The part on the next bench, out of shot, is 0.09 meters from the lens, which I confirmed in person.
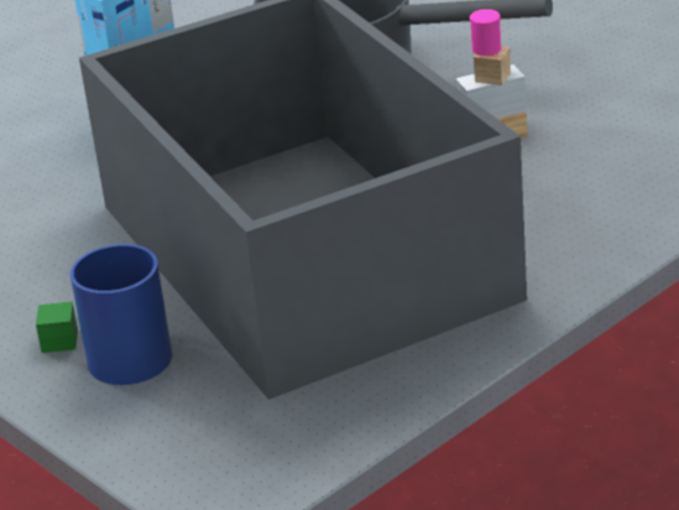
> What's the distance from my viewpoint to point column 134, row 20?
approximately 1.94 meters
